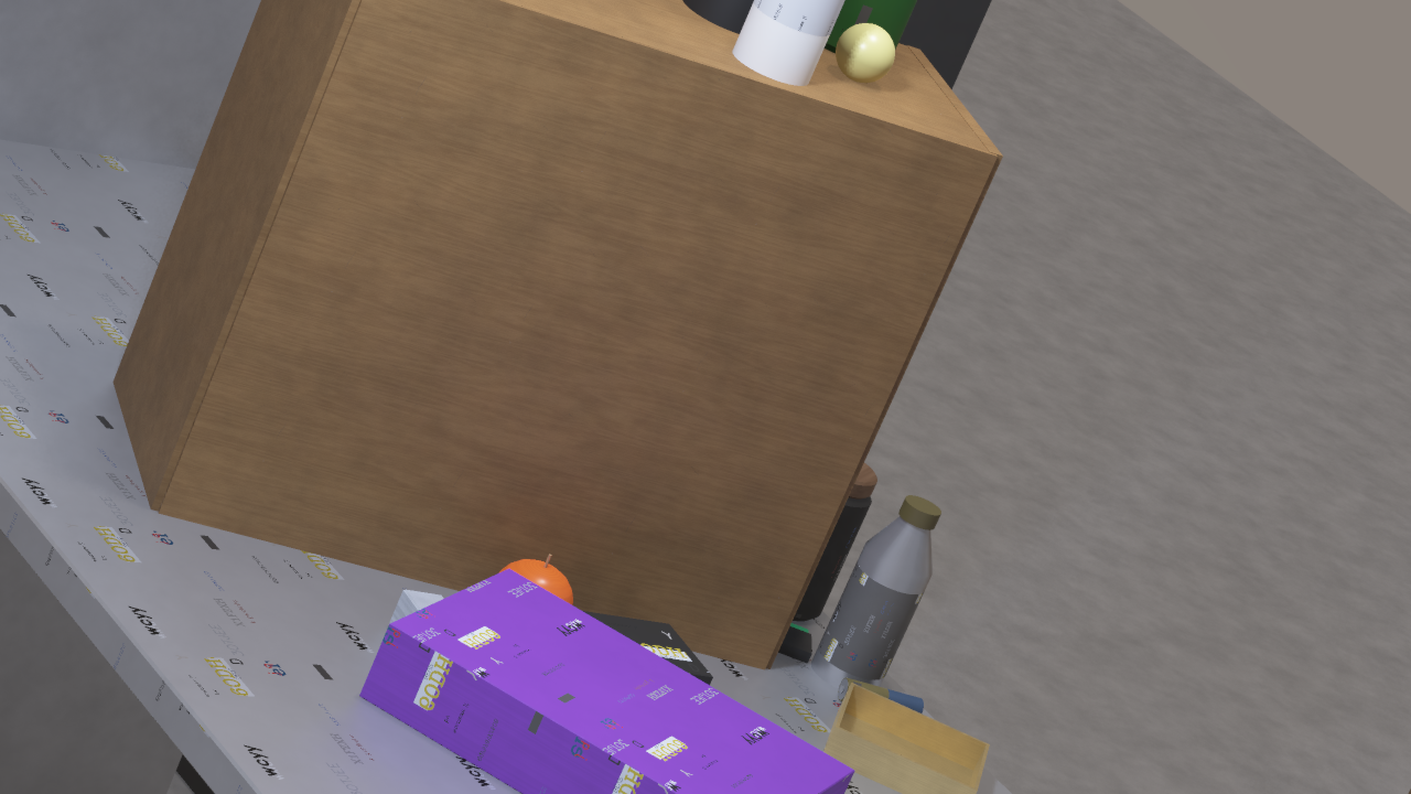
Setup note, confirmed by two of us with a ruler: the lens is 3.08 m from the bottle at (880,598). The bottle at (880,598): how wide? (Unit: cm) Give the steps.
Distance from the camera = 308.0 cm, as given
Endpoints: (849, 578), (915, 609)
Span in pixels = √((915 - 849)² + (609 - 578)²) = 73 px
Focal length ≈ 4490 px
True span = distance from the camera · span in pixels / focal length = 308.0 · 73 / 4490 = 5.0 cm
